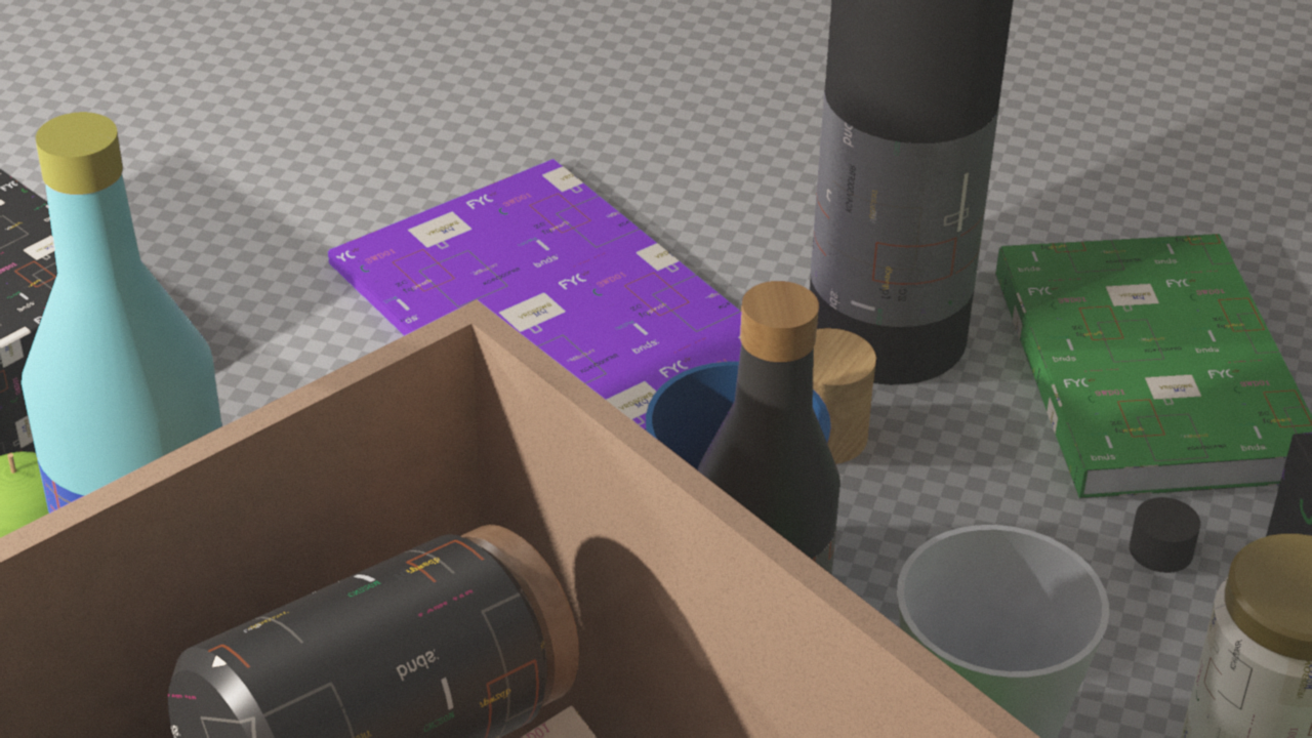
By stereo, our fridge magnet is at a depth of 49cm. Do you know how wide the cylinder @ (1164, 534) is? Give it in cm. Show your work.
Depth ≈ 109.7 cm
Edge pixels: (1133, 528), (1196, 541)
Apparent size = √((1196 − 1133)² + (541 − 528)²) = 64 px
Focal length ≈ 2270 px
Physical size = depth × apparent size / focal length = 109.7 × 64 / 2270 = 3.1 cm
